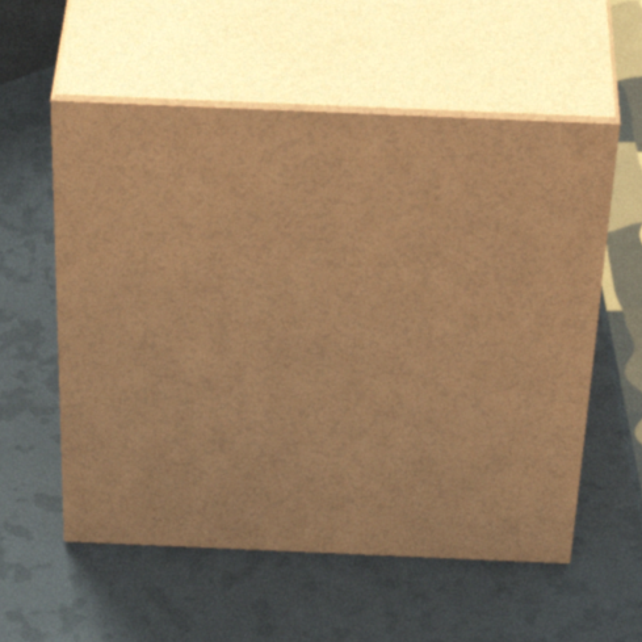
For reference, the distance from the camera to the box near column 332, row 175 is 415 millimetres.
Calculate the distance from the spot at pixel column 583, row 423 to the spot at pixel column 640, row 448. 1225 millimetres
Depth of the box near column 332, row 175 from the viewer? 415 millimetres
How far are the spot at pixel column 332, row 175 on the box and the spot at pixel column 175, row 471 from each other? 61 millimetres
